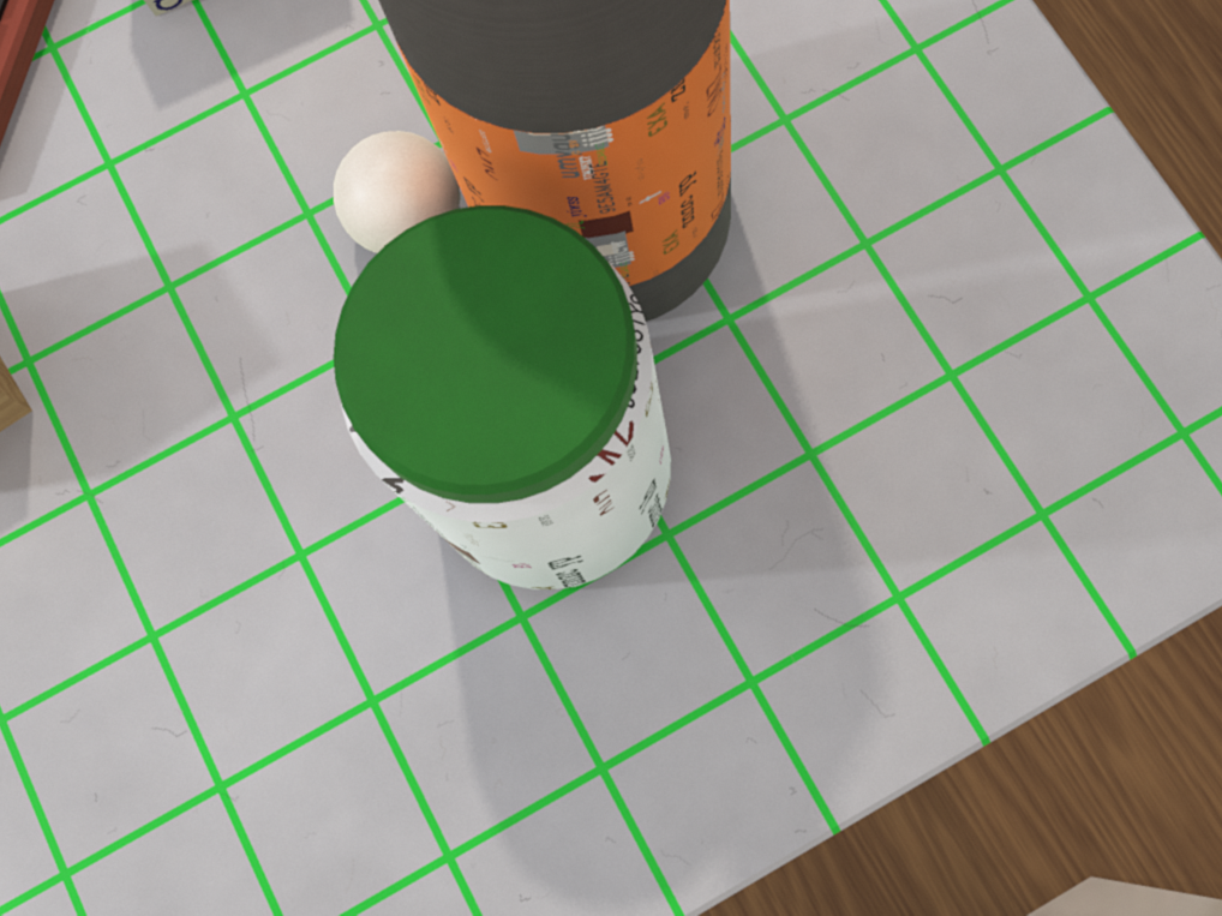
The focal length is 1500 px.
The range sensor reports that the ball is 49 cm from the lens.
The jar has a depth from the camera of 36.2 cm.
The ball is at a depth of 49 cm.
